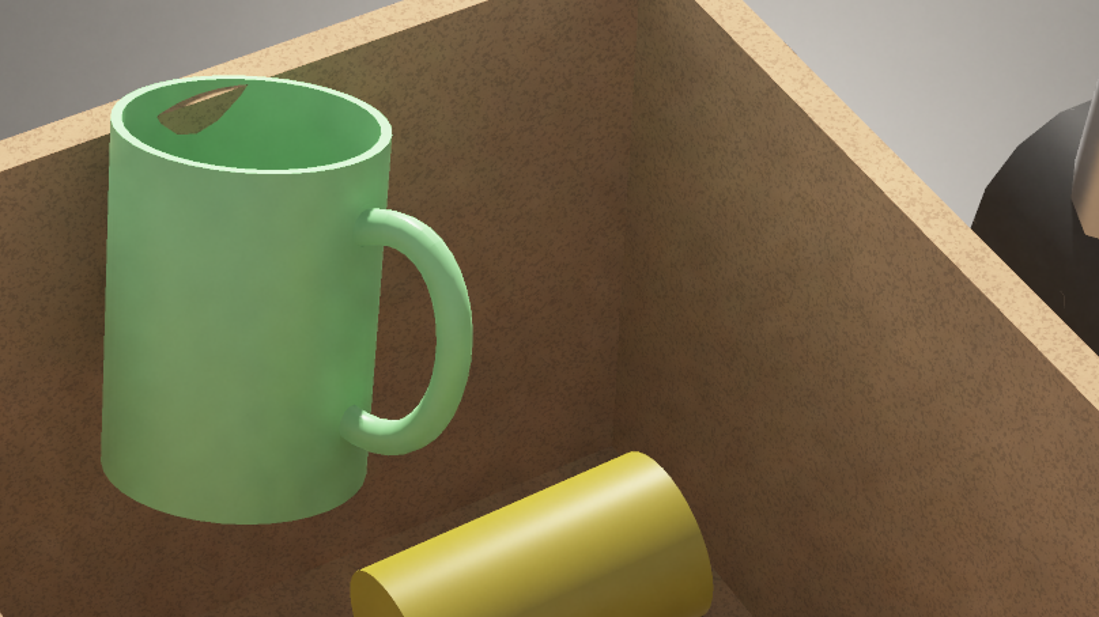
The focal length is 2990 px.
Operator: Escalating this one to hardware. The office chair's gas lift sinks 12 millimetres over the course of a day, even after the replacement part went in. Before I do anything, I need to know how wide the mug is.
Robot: approx. 103 millimetres
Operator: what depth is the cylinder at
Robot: approx. 764 millimetres
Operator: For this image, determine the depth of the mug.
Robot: approx. 814 millimetres
